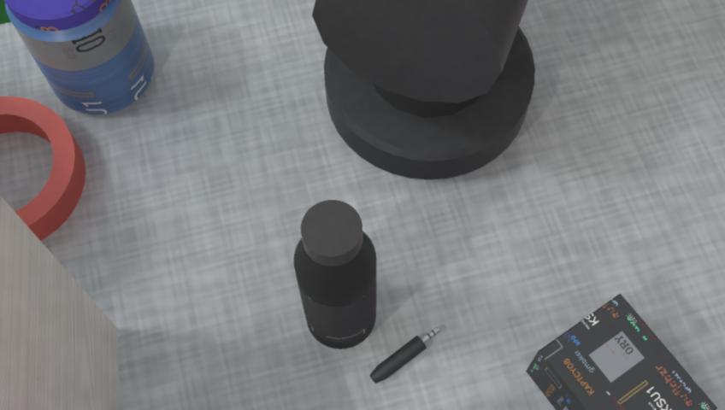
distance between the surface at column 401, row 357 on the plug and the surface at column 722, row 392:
7.6 in
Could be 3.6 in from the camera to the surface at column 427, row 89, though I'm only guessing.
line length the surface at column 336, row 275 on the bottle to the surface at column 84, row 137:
10.1 in
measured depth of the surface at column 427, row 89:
20.2 in
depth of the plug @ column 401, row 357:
21.2 in
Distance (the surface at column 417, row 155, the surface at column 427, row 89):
2.6 in
